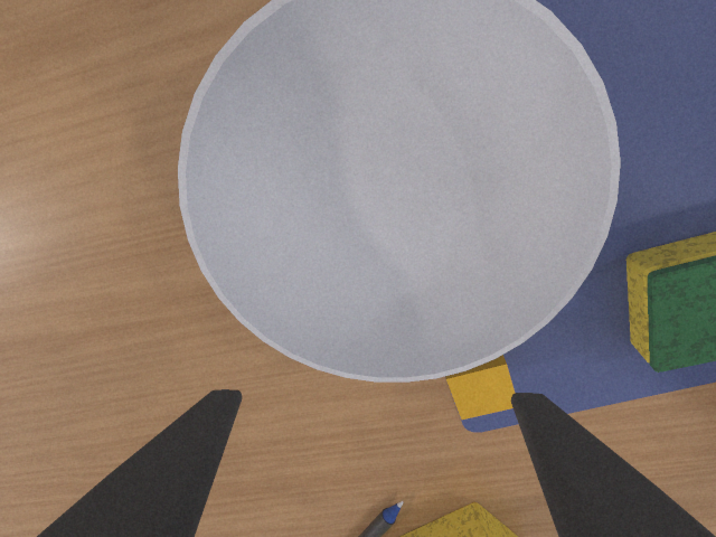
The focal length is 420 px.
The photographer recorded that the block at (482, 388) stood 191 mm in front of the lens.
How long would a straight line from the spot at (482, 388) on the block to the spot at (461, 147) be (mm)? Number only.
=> 107
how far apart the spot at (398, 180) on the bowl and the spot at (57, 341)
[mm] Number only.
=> 203
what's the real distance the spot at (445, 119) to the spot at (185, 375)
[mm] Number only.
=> 190
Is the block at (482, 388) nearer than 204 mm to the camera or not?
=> yes
